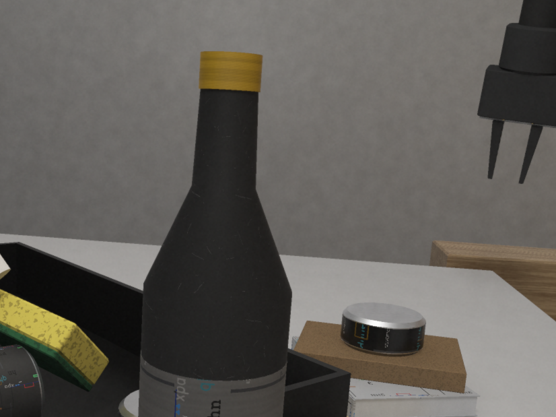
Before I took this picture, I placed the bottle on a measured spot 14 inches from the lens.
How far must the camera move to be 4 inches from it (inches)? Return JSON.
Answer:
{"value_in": 10}
